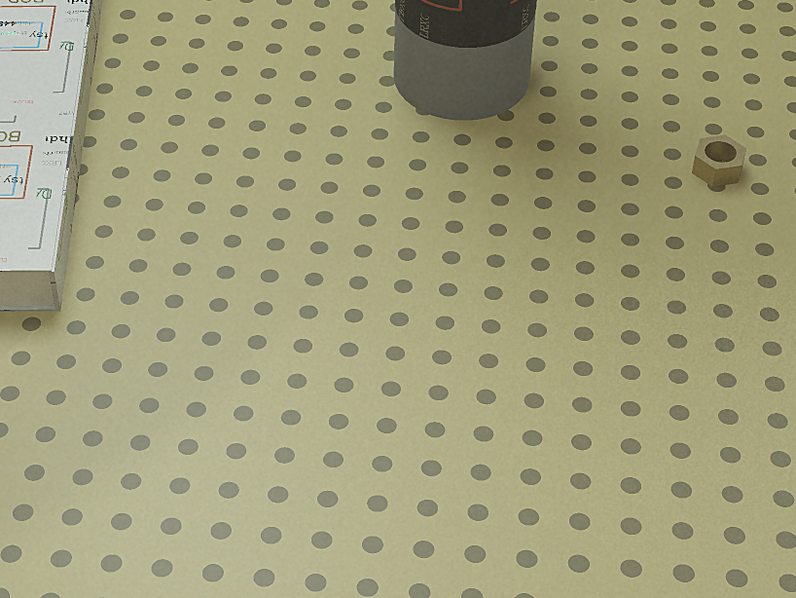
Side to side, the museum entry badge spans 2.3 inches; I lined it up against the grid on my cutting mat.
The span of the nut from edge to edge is 0.8 inches.
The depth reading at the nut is 29.7 inches.
